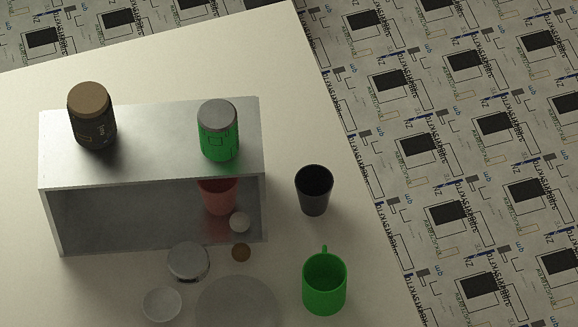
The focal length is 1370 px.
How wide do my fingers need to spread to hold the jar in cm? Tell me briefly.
The width across the jar works out to 8 centimetres.
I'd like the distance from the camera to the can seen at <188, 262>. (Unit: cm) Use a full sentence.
The z-distance from the camera to the can seen at <188, 262> is 274 centimetres.
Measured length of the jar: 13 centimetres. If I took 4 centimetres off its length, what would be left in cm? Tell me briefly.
Going by the figure you gave, it's 9 centimetres.
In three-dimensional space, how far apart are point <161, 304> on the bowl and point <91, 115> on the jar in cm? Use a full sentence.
A string stretched from point <161, 304> on the bowl to point <91, 115> on the jar would measure 43 centimetres.
